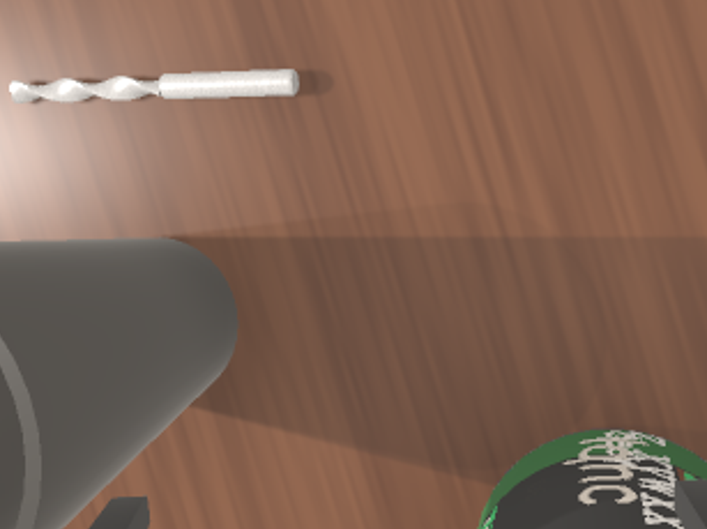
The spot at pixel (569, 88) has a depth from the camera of 20 centimetres.
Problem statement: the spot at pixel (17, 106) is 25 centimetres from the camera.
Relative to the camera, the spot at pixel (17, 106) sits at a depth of 25 centimetres.
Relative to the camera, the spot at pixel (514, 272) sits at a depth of 22 centimetres.
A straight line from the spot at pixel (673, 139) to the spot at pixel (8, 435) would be 18 centimetres long.
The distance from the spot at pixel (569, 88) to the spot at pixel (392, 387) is 10 centimetres.
